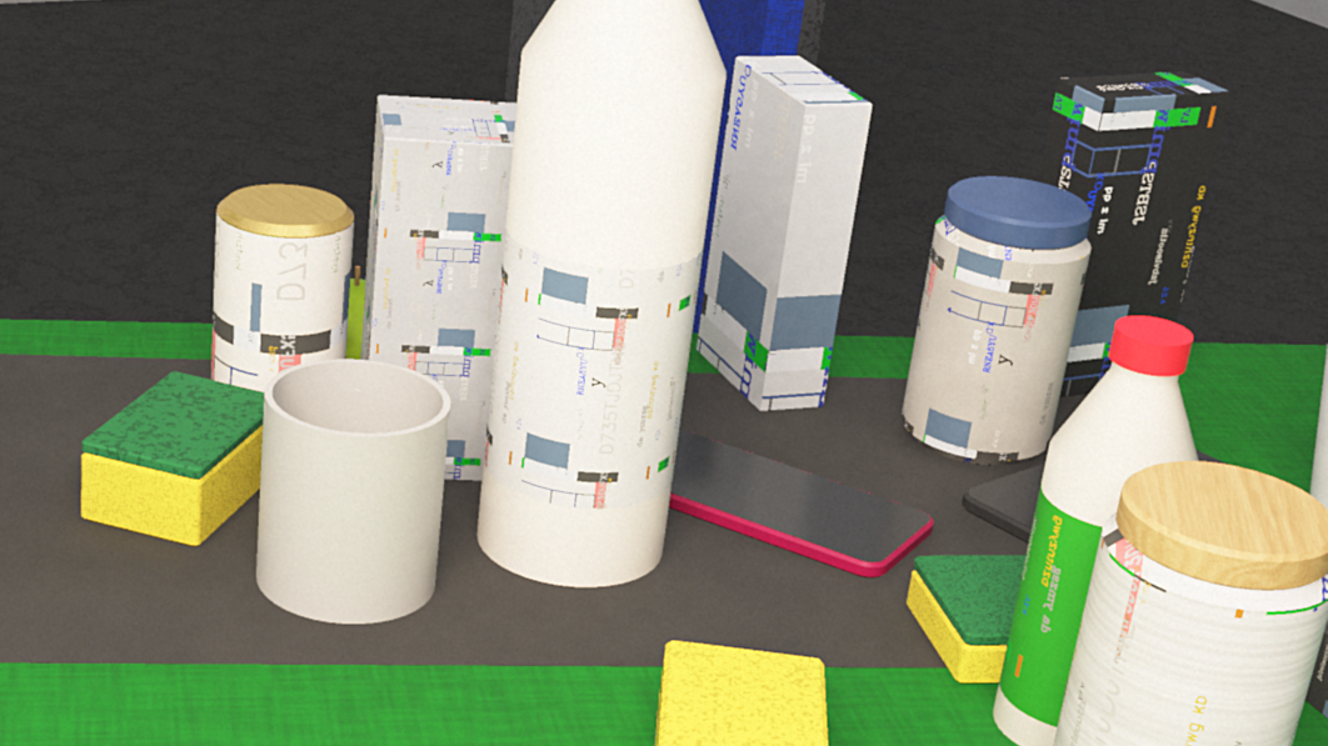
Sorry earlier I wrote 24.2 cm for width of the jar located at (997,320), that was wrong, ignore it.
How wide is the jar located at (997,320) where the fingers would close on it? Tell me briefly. Edge to edge, the jar located at (997,320) spans 7.7 cm.
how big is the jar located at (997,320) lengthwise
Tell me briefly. The true length of the jar located at (997,320), not its pixel size, is 14.9 cm.
